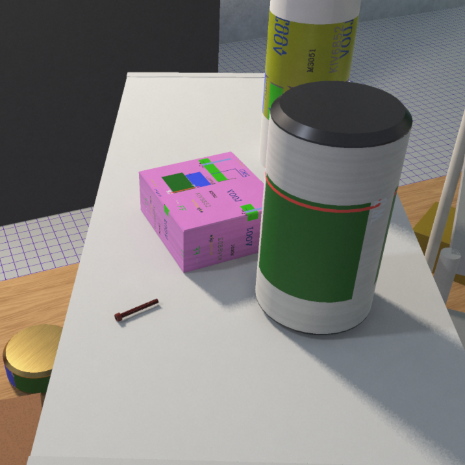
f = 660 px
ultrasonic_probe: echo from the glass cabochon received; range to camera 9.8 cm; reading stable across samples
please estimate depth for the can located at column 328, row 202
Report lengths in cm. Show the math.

Real size ~ 6.3 cm
Edge pixels: (263, 193), (390, 221)
Apparent size = sqrt((390 - 263)**2 + (221 - 193)**2) = 130 px
Distance from the camera = focal length * real size / apparent size = 660 * 6.3 / 130 = 32.0 cm
